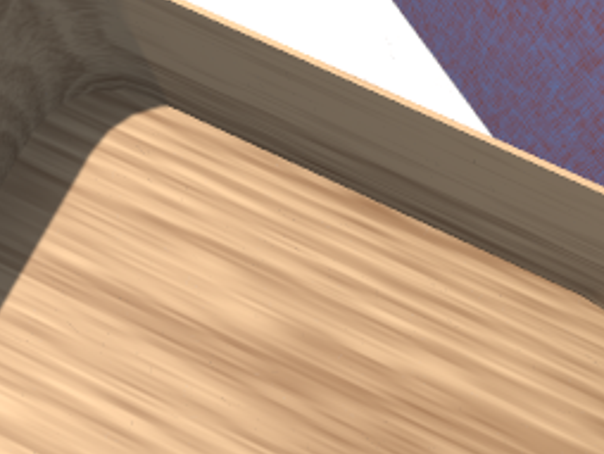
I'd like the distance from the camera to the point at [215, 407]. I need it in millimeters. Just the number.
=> 295
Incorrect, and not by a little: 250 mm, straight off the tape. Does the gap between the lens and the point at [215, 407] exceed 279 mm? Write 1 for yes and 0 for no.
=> 0
